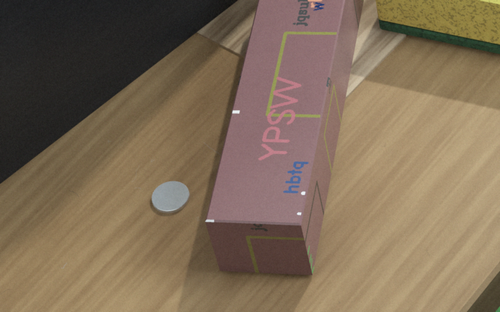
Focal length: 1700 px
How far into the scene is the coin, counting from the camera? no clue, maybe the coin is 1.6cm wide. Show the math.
Real size ≈ 1.8 cm
Edges: (152, 203), (188, 191)
Size in pixels = √((188 − 152)² + (203 − 191)²) = 38 px
Depth = focal length × real size ÷ size in pixels = 1700 × 1.8 ÷ 38 = 80.5 cm
